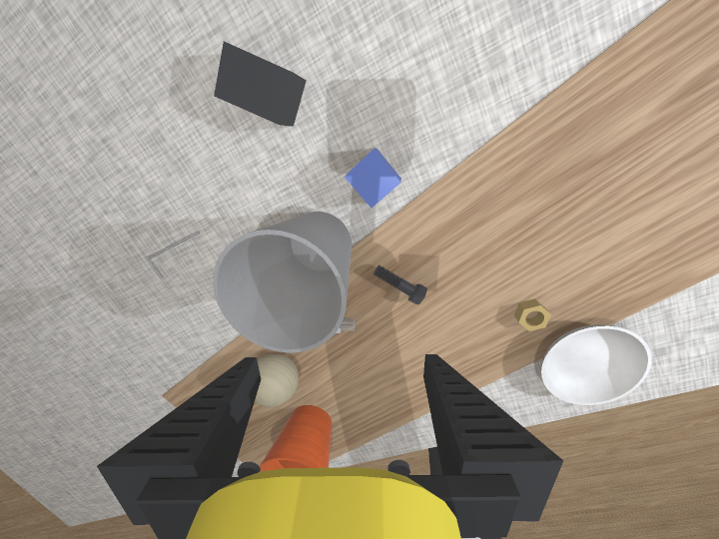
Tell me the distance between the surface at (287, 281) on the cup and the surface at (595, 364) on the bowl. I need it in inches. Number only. 12.7
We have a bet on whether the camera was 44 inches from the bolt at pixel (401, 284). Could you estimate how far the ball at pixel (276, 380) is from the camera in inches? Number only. 12.8
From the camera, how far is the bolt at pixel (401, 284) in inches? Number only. 11.8
